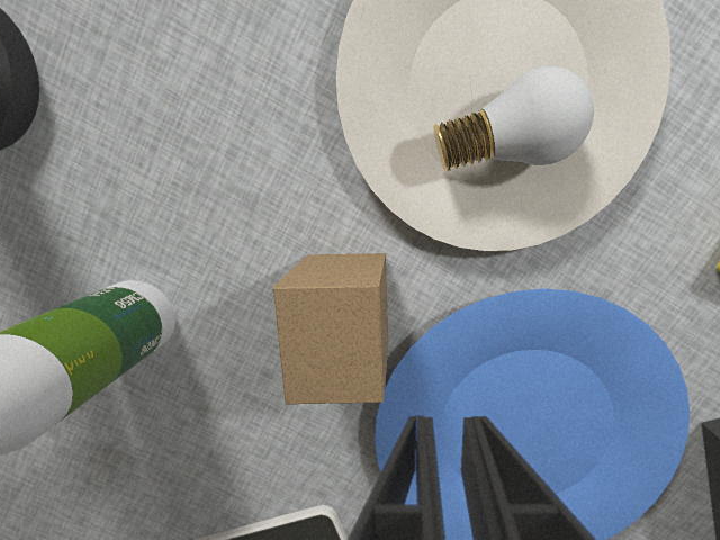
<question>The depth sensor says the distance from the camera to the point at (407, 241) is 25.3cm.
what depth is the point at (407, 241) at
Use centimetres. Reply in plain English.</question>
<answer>Along the camera's viewing axis, the point at (407, 241) is 25.3cm out.</answer>
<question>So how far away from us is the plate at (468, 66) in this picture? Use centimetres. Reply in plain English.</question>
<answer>The camera sees the plate at (468, 66) at a depth of 22.1cm.</answer>
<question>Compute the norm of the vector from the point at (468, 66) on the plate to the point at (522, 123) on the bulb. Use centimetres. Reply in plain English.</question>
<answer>Measured in 3D, the distance from the point at (468, 66) on the plate to the point at (522, 123) on the bulb is 5.8cm.</answer>
